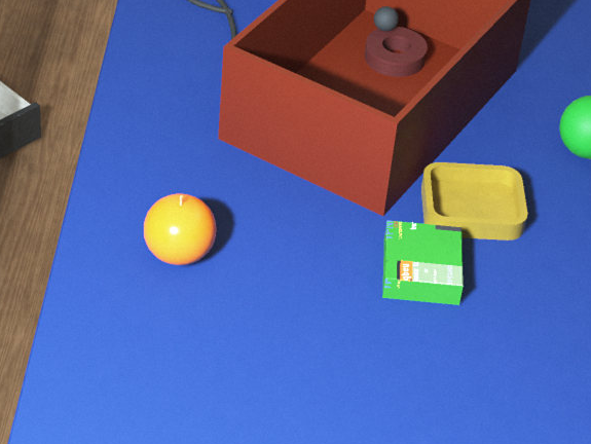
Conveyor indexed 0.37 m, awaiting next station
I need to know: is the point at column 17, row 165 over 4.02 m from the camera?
no
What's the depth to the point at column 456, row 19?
1.88 m
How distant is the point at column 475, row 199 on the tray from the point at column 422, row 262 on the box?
0.14 m
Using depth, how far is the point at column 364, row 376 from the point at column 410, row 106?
0.28 m
